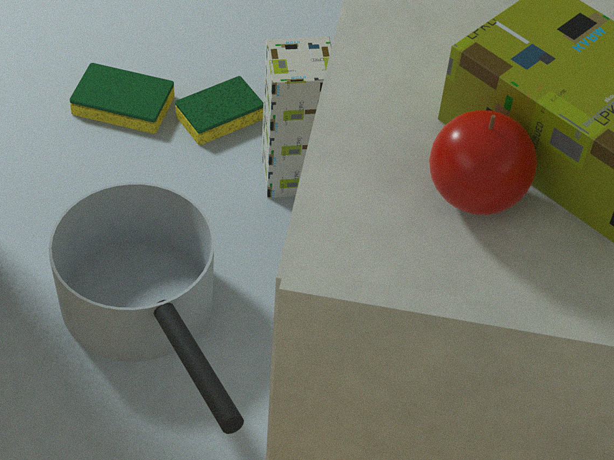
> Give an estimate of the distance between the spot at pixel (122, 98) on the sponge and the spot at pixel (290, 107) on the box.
around 0.27 m
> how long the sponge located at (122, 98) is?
around 0.12 m
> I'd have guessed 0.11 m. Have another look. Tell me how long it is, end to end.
around 0.12 m
